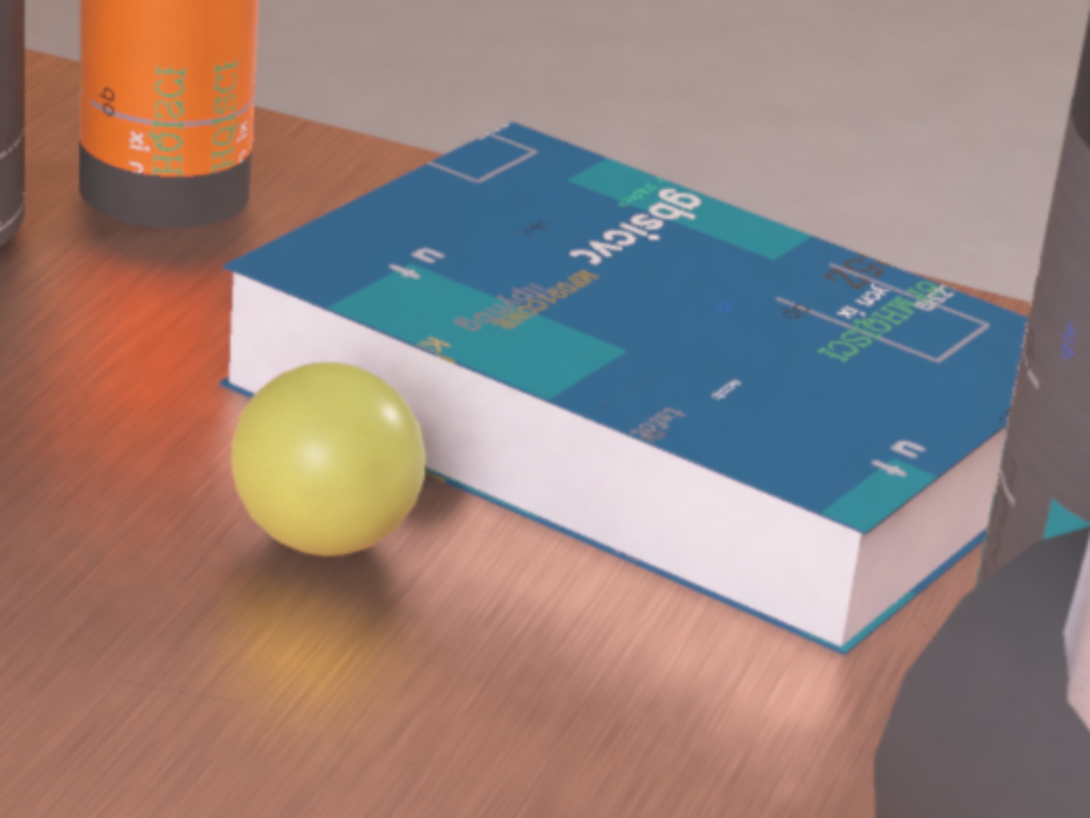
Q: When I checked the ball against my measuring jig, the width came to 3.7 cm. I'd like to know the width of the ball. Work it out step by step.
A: Actual size = 3.7 cm (your figure)
So the width is 3.7 cm.
